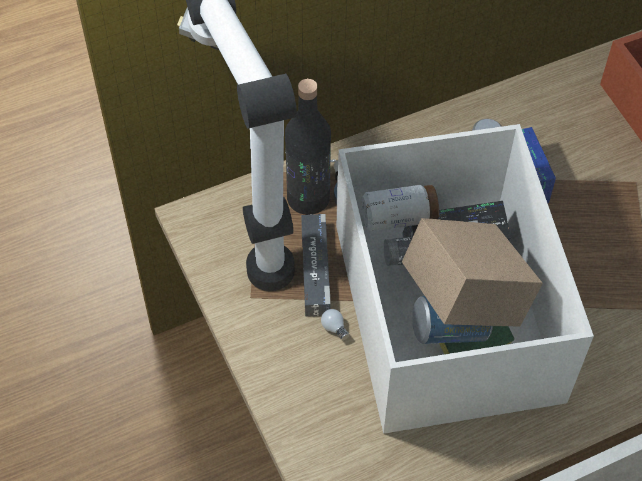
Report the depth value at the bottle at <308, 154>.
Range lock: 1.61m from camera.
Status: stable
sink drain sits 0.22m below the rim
It's 1.61m away.
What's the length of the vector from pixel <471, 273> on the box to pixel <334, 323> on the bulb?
0.25m
